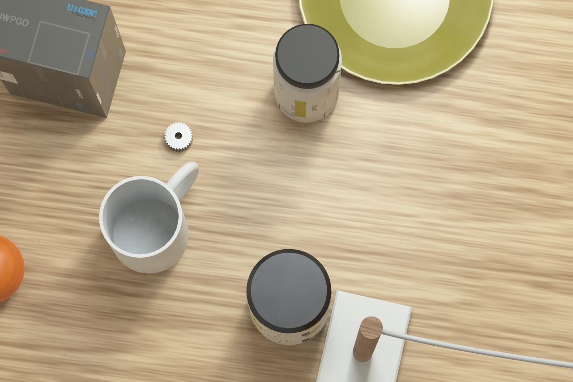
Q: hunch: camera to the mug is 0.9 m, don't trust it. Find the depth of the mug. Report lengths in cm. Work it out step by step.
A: True span ≈ 7.6 cm
Edge pixels: (100, 206), (186, 220)
Span in the image = √((186 - 100)² + (220 - 206)²) = 87 px
Focal length ≈ 1820 px
Distance = focal length × true span / span in the image = 1820 × 7.6 / 87 = 159.0 cm
